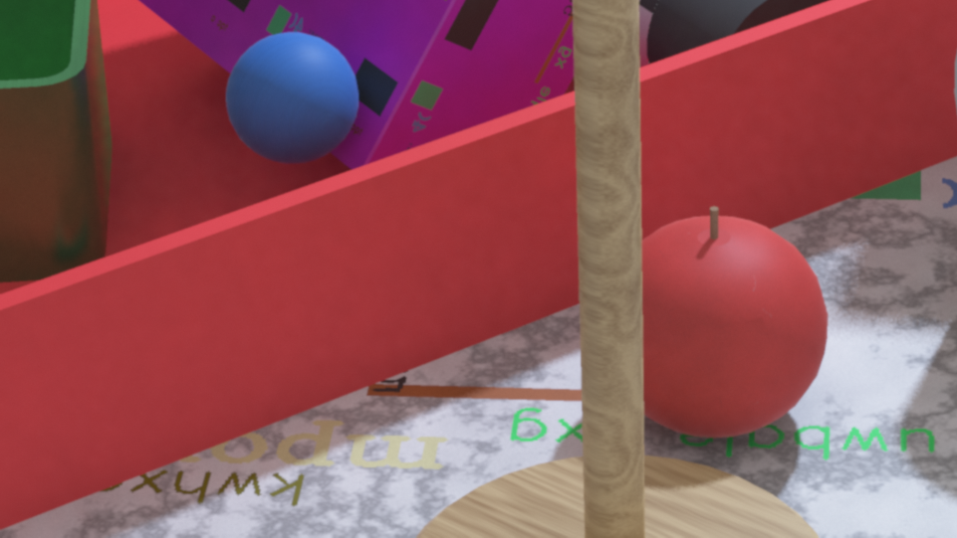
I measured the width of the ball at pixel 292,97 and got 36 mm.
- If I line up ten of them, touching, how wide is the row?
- 360 mm
